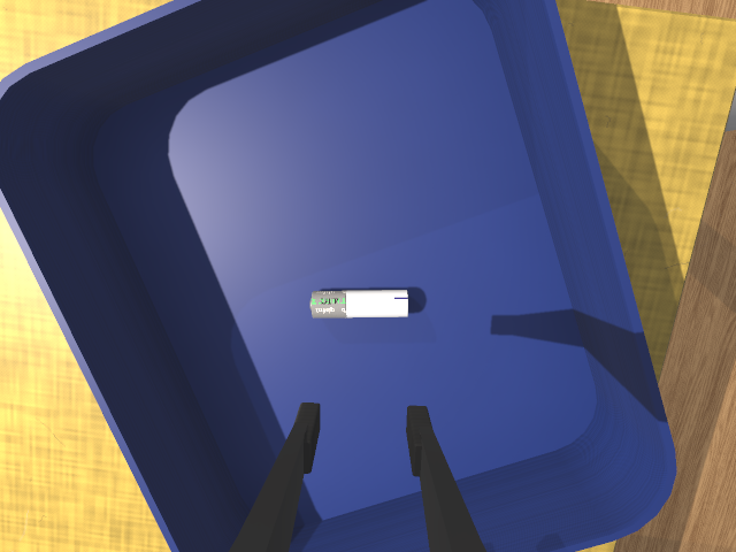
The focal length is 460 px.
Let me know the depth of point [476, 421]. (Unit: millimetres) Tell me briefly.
258 mm or so.
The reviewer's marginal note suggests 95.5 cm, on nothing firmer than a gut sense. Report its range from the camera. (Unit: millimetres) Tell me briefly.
Somewhere near 258 mm.
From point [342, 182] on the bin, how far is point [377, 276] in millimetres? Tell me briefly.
It comes to 53 mm.
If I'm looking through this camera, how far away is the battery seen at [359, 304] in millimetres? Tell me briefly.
233 mm or so.
